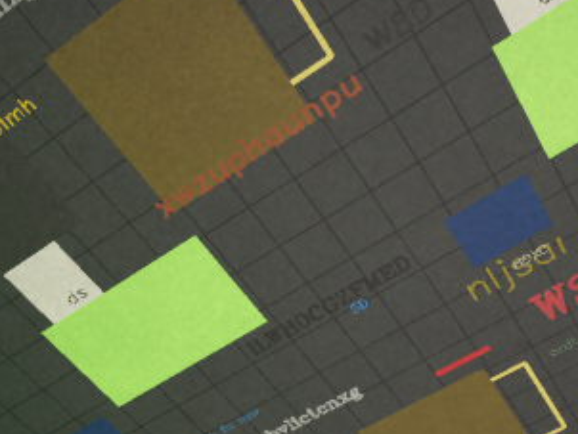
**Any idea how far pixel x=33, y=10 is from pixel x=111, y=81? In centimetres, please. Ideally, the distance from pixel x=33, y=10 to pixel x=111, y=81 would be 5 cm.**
5.2

